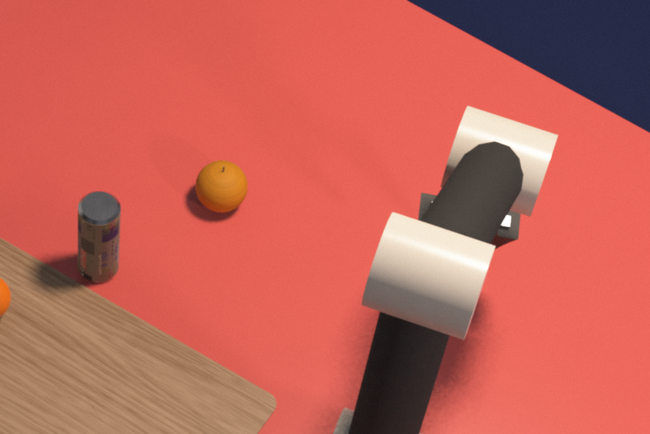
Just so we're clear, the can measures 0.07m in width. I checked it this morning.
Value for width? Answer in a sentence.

The physical width of the can comes out to 0.07m.

